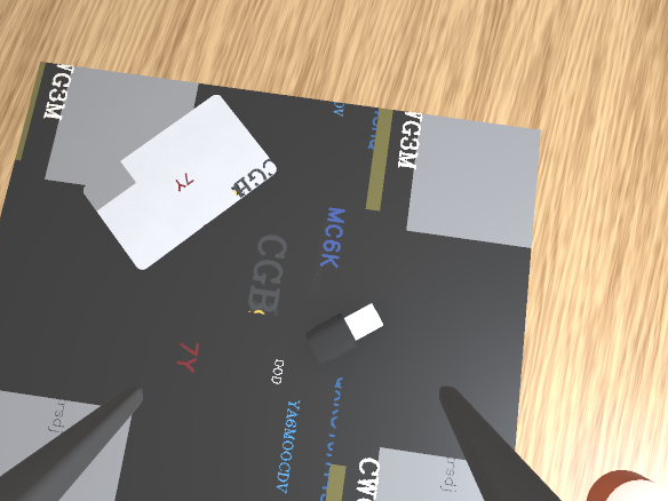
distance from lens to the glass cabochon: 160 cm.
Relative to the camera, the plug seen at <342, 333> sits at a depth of 19 cm.
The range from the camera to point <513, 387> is 19.9 cm.
